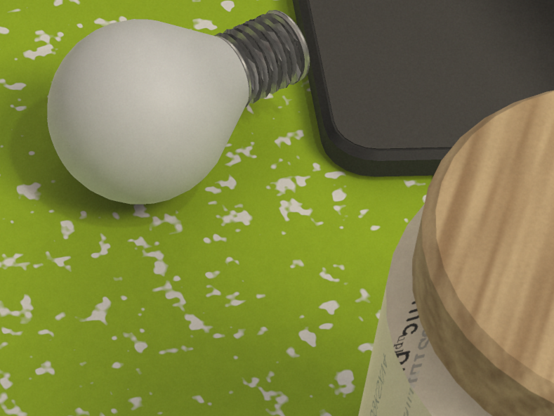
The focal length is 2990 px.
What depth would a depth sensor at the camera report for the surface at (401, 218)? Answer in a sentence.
The camera sees the surface at (401, 218) at a depth of 64.3 centimetres.

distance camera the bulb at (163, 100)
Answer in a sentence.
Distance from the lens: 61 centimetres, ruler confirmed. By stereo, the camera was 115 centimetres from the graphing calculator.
The camera is separated from the bulb at (163, 100) by 61 centimetres.

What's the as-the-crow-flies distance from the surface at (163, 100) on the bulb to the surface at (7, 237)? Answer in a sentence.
The segment joining the surface at (163, 100) on the bulb and the surface at (7, 237) has a length of 4.7 centimetres.

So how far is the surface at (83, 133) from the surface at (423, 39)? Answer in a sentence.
Measured point to point, the surface at (83, 133) and the surface at (423, 39) are 9.5 centimetres apart.

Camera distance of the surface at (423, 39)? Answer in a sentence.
In camera coordinates, the surface at (423, 39) has a depth of 67 centimetres.

